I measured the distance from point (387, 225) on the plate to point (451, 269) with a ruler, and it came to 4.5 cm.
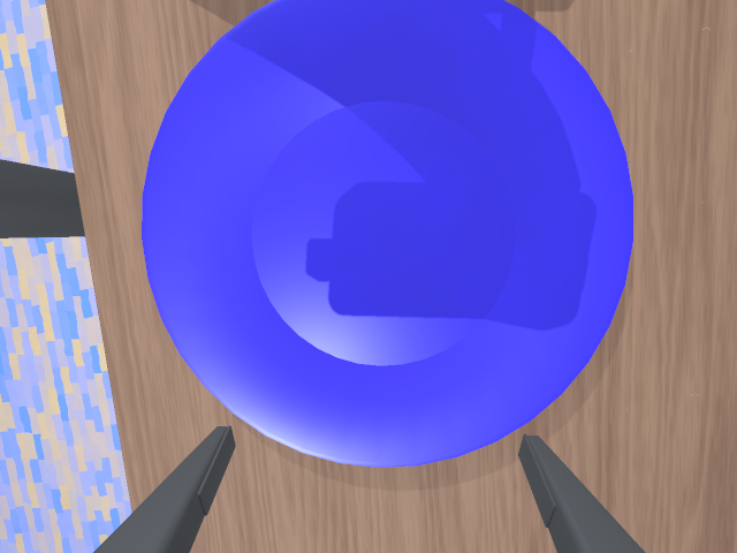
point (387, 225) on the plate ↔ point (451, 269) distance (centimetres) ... 4.5
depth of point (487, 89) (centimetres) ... 19.2
